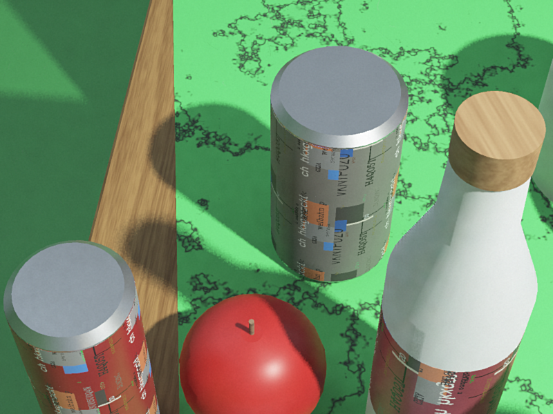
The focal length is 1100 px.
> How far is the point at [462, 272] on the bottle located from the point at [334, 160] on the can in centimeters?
Somewhere around 12.5 cm.
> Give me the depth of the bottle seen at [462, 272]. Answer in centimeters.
Roughly 40.2 cm.
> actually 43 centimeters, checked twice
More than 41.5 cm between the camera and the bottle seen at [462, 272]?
Yes
